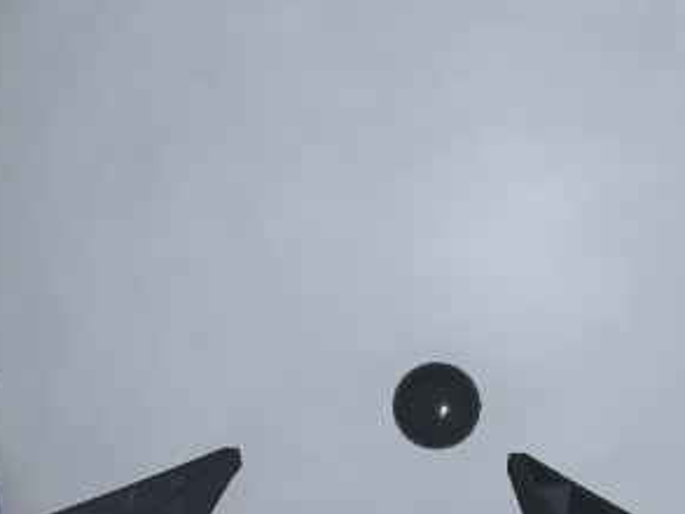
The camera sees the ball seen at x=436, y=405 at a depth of 14.2 centimetres.
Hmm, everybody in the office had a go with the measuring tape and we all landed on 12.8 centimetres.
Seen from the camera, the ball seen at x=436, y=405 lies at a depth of 12.8 centimetres.
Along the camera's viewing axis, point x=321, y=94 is 16.7 centimetres out.
